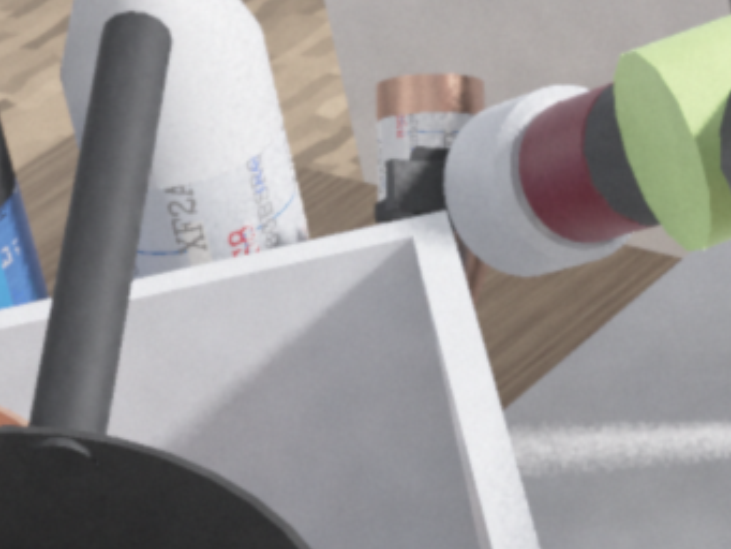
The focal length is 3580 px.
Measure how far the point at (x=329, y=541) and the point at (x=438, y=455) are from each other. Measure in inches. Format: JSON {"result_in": 2}
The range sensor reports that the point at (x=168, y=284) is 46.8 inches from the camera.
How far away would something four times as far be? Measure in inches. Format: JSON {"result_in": 187.2}
